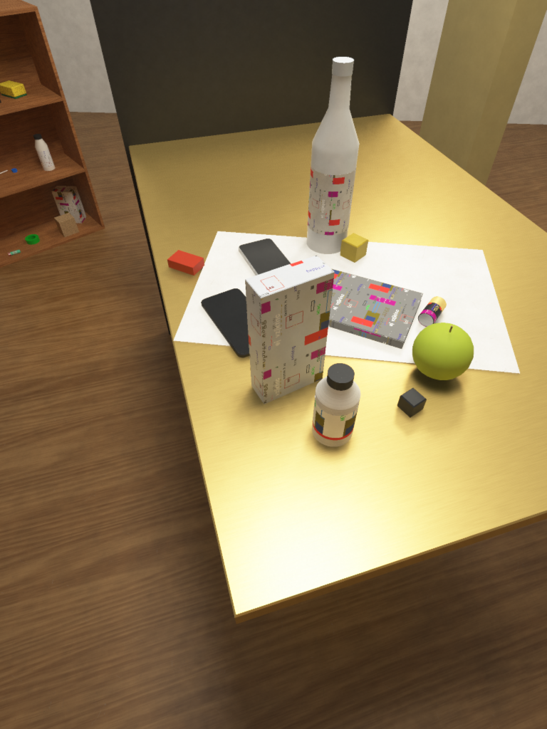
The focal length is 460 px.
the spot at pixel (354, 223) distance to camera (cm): 93
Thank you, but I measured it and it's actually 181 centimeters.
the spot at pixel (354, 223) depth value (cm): 181
